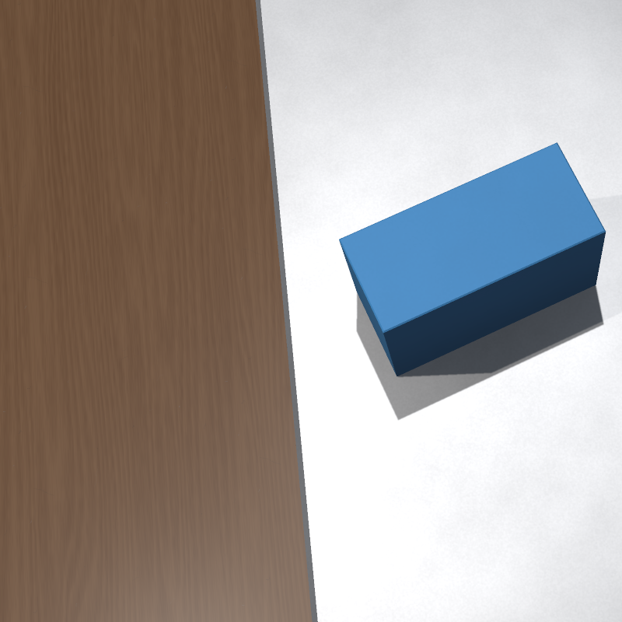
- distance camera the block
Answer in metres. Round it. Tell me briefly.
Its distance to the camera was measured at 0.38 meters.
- You said it's 0.38 meters.
